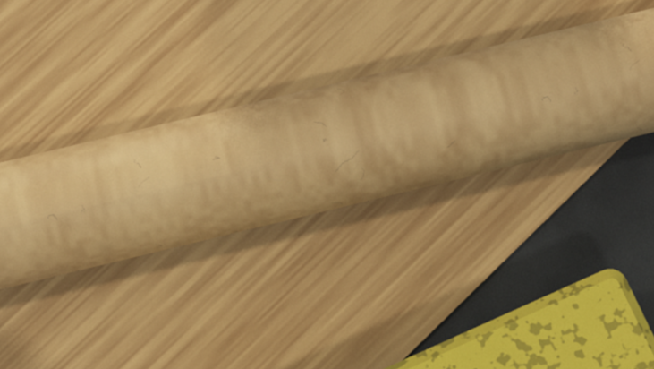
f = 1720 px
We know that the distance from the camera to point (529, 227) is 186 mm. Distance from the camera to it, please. The stated value is 186 mm.
